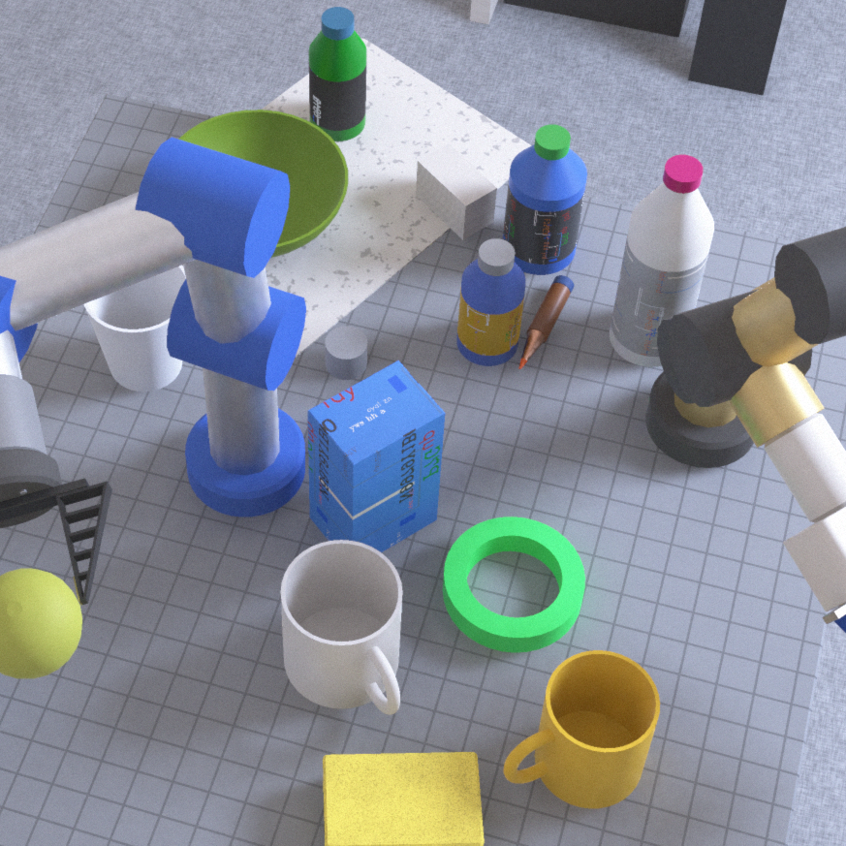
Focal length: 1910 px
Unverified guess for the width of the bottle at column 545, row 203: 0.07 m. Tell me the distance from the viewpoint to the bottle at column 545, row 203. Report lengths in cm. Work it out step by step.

True size: about 6.6 cm
Endpoints: (506, 195), (582, 204)
Size in pixels = sqrt((582 - 506)^2 + (204 - 195)^2) = 77 px
Distance = focal length * true size / size in pixels = 1910 * 6.6 / 77 = 163.7 cm
